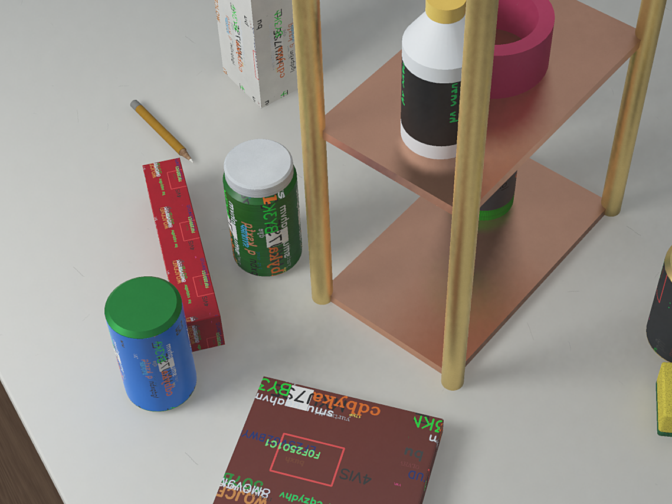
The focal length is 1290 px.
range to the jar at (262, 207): 46.3 inches
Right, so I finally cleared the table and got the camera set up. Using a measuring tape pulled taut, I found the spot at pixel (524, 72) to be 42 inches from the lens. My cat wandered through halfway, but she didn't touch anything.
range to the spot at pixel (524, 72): 42 inches
